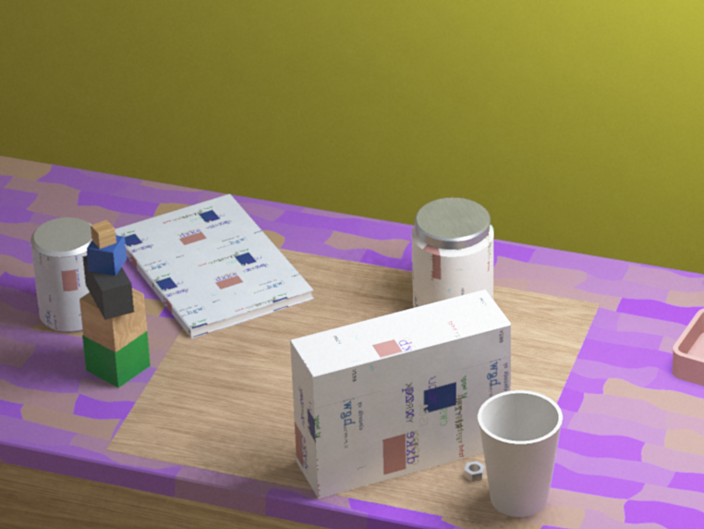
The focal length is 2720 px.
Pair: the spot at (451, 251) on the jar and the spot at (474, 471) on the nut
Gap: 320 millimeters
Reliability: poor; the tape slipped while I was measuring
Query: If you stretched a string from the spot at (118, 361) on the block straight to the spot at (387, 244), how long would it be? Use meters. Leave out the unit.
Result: 0.39
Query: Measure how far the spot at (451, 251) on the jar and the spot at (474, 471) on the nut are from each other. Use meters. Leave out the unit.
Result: 0.27
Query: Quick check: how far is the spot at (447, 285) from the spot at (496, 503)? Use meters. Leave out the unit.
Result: 0.31
